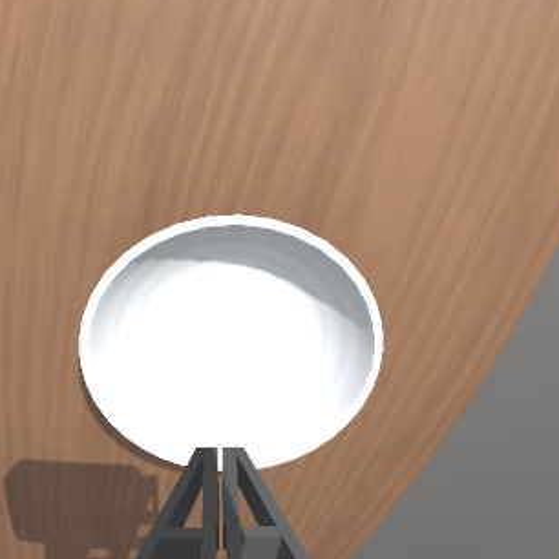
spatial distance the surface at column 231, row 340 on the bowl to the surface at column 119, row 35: 4.5 inches
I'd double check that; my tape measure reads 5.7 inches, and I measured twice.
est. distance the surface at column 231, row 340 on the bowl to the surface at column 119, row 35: 5.7 inches
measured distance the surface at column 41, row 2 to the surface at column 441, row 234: 8 inches
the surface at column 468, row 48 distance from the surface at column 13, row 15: 7.5 inches
